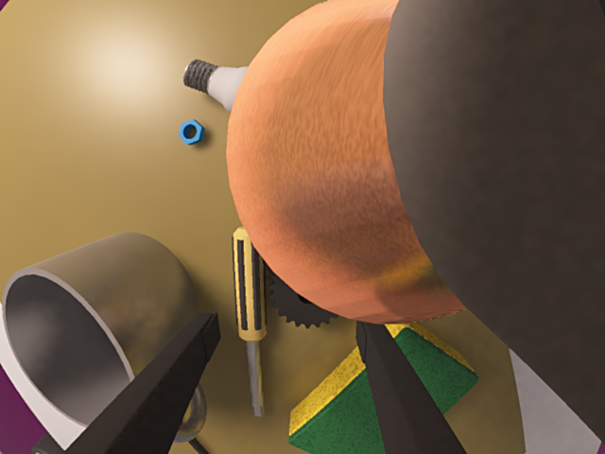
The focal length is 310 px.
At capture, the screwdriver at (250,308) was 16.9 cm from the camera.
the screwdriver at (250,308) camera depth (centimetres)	16.9
